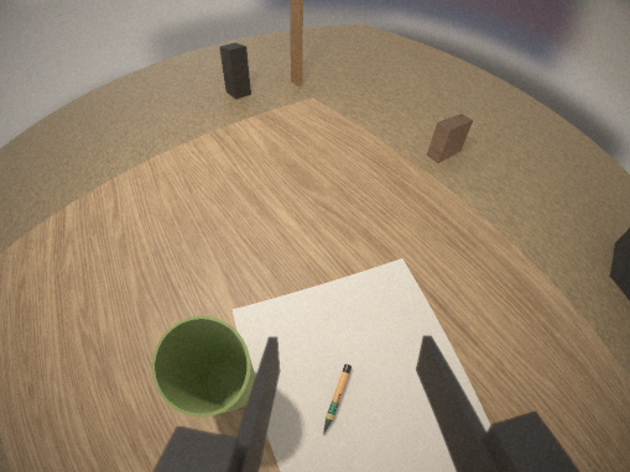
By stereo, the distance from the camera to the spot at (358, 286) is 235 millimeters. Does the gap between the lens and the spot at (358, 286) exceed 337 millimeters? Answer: no
